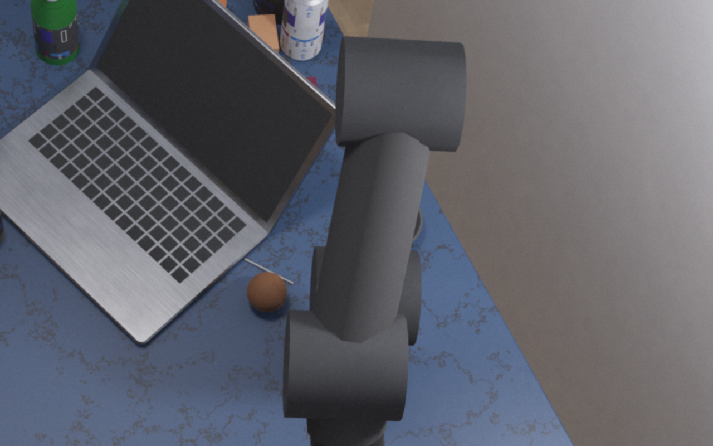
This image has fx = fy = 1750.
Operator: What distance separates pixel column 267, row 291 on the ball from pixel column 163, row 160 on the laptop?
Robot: 0.23 m
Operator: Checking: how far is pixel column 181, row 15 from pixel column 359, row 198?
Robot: 0.56 m
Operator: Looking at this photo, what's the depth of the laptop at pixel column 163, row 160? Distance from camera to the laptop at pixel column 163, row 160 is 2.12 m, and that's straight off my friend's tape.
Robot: 2.12 m
